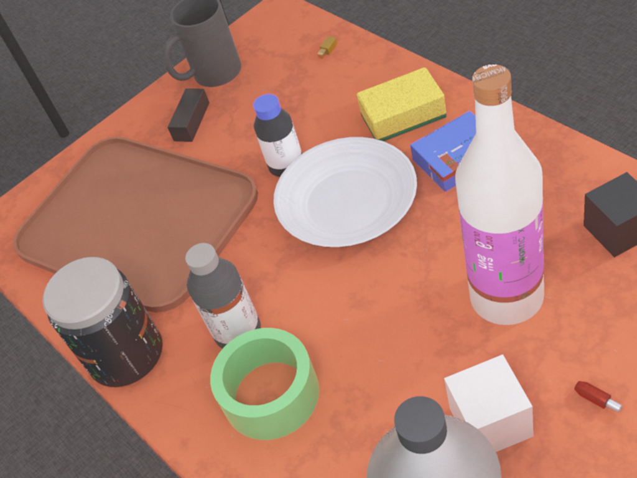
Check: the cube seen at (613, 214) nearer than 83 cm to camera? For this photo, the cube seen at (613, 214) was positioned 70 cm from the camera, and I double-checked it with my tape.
Yes

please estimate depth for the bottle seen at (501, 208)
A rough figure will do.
60 cm

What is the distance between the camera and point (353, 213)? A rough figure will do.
80 cm

